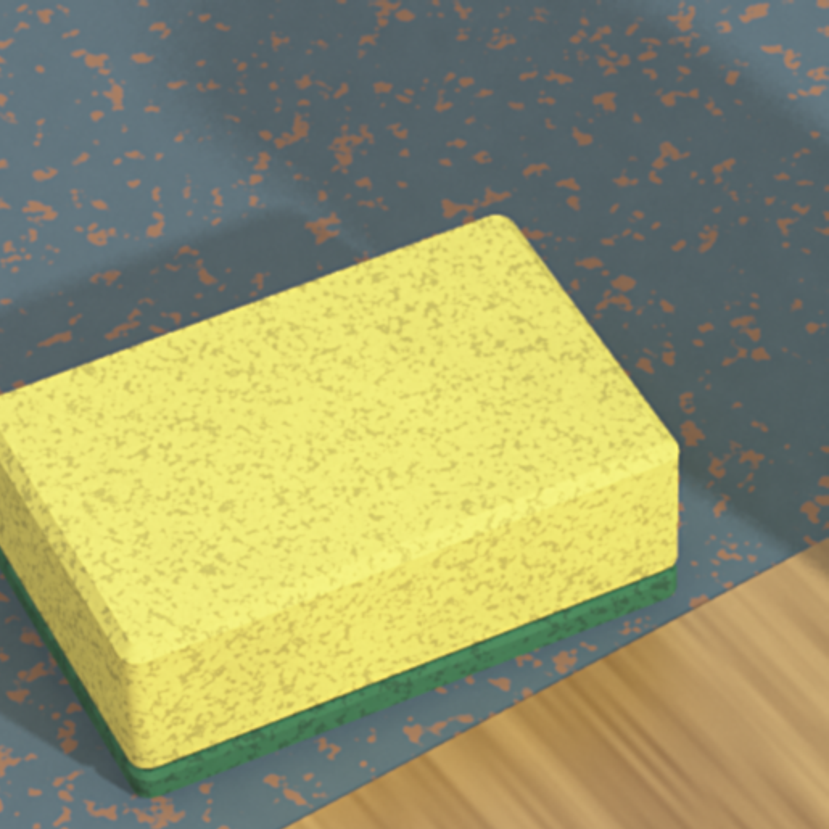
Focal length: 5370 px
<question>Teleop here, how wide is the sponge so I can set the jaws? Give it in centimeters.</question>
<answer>6.6</answer>
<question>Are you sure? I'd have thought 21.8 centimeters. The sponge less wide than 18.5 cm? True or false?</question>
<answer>True.</answer>
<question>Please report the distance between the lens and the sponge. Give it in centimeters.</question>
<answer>79.9</answer>
